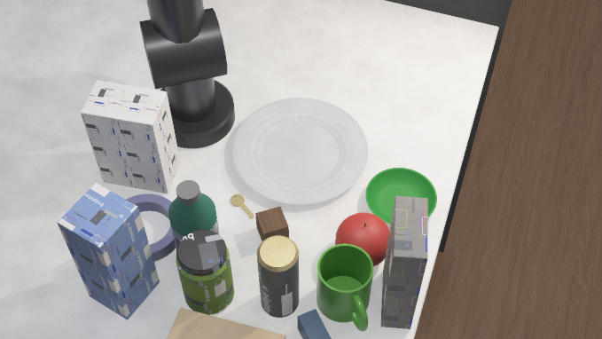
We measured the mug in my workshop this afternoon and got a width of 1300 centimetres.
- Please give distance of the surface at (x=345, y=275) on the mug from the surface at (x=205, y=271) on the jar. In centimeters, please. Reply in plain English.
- My estimate is 22.2 centimetres.
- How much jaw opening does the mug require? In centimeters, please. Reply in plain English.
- About 7 centimetres, going by the photo. Is 1300 centimetres a typo?
